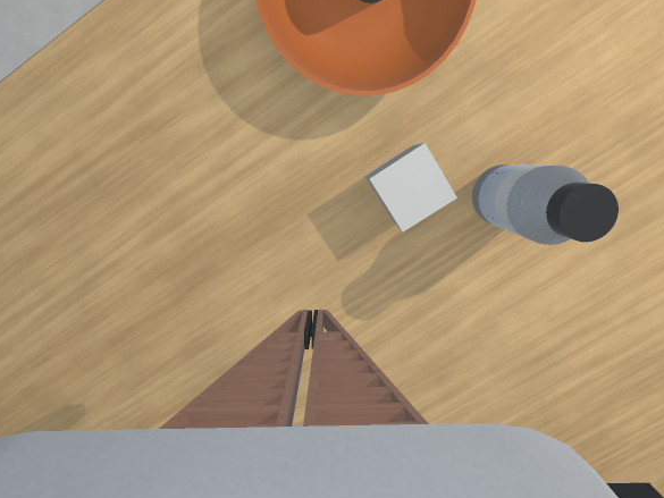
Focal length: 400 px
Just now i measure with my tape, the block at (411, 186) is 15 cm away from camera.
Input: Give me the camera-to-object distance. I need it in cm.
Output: 15 cm.
